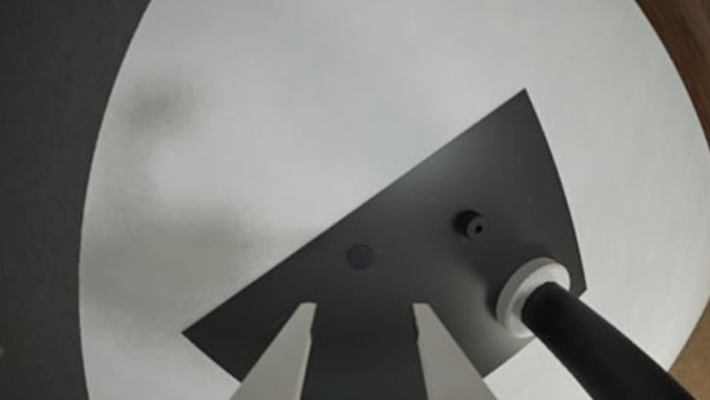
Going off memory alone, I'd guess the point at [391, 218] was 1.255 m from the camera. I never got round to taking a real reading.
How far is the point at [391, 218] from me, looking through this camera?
Approximately 0.236 m.

